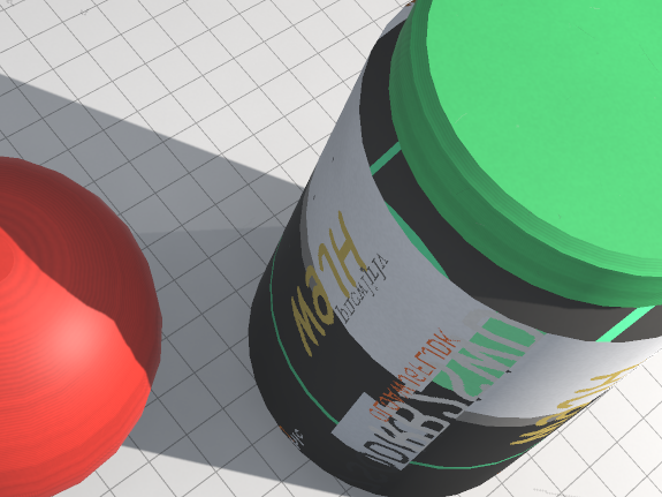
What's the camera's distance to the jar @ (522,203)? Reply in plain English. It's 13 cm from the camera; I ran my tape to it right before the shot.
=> 13 cm.
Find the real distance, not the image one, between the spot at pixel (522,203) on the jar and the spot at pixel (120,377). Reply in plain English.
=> It comes to 6.3 cm.
